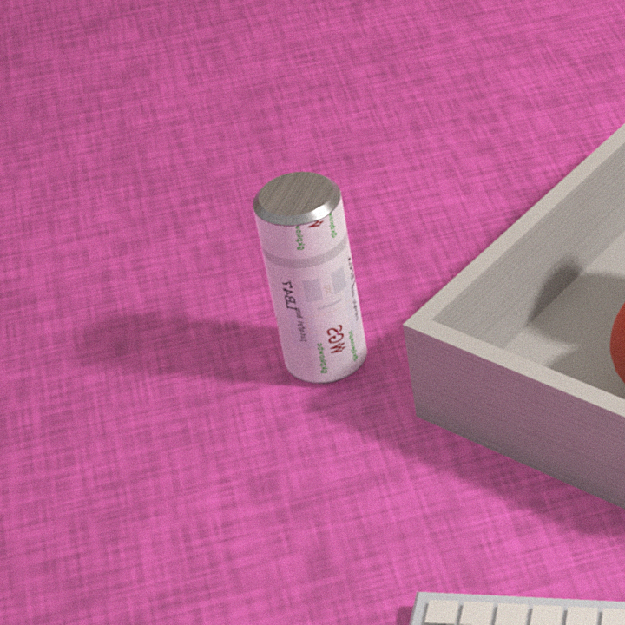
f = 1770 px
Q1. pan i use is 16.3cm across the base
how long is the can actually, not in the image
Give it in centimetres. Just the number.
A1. 13.9

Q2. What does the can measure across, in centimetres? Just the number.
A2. 5.2

